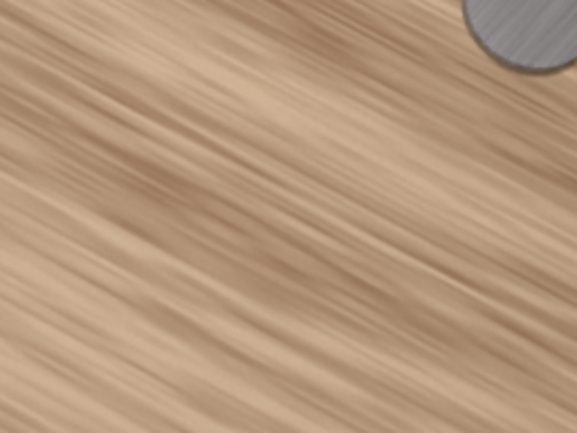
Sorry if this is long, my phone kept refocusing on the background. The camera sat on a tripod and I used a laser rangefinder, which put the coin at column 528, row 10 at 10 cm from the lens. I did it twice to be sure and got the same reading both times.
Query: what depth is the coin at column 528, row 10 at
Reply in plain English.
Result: Along the camera's viewing axis, the coin at column 528, row 10 is 10 cm out.
